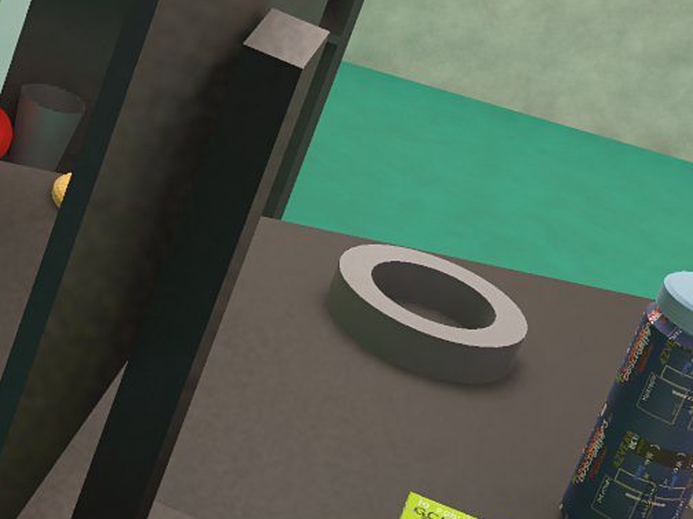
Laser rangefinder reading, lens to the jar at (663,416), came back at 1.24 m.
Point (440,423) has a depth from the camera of 1.33 m.
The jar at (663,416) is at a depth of 1.24 m.
